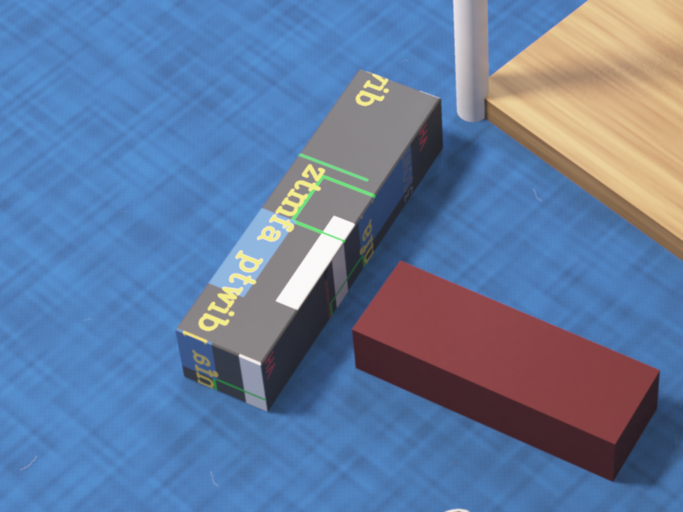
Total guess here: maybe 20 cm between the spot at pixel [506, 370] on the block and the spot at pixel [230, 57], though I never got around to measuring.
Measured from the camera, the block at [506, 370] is 108.5 cm away.
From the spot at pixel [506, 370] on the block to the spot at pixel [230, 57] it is 26.2 cm.
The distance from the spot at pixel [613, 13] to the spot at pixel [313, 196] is 20.1 cm.
